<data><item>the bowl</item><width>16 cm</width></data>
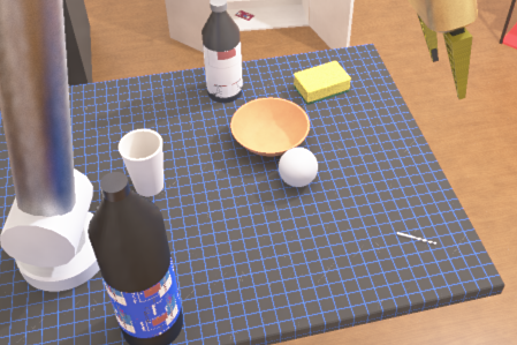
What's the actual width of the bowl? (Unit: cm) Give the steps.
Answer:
Real size ≈ 16.0 cm (as stated)
There's nothing to calculate: the width is 16.0 cm.
